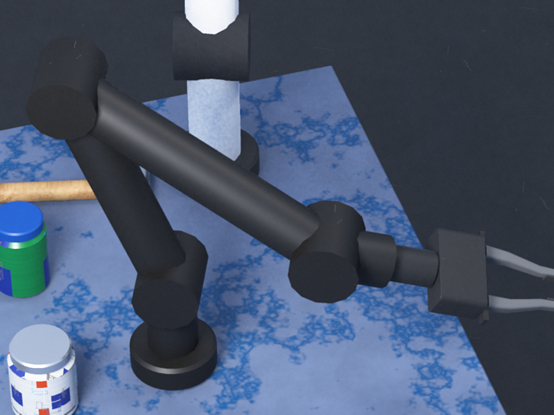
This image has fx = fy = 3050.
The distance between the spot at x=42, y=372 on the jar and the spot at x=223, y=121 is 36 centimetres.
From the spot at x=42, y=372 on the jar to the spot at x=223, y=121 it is 36 centimetres.
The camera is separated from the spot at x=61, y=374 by 269 centimetres.
